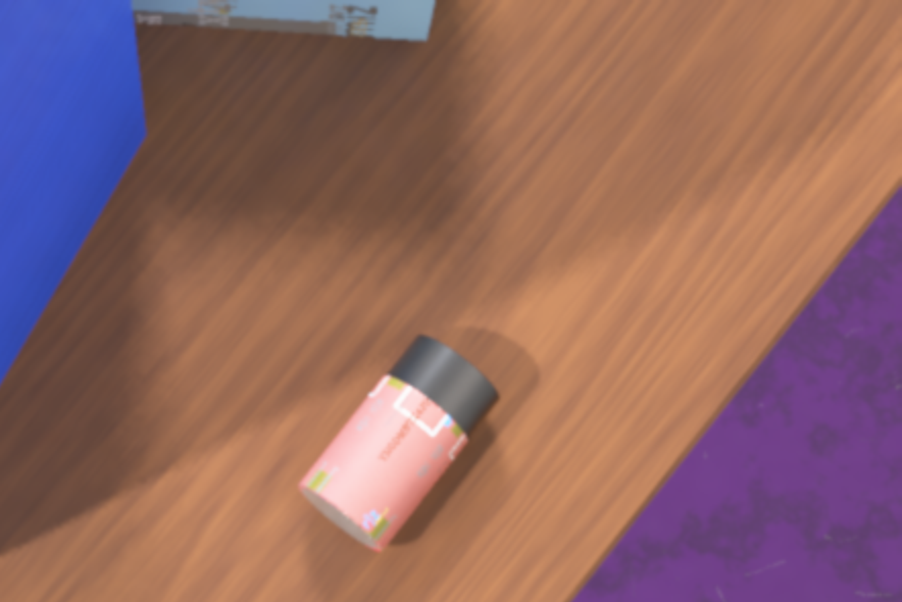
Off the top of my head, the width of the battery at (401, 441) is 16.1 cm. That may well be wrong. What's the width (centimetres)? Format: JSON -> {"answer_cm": 3.1}
